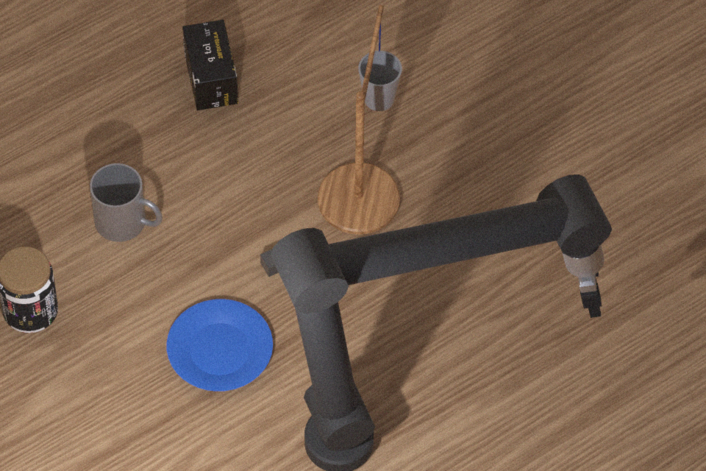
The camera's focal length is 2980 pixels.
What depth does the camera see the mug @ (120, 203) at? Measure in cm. 481 cm
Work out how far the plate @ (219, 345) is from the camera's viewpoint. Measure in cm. 467 cm
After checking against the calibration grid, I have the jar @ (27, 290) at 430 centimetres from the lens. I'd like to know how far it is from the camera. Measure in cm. 430 cm
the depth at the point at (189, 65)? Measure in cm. 460 cm
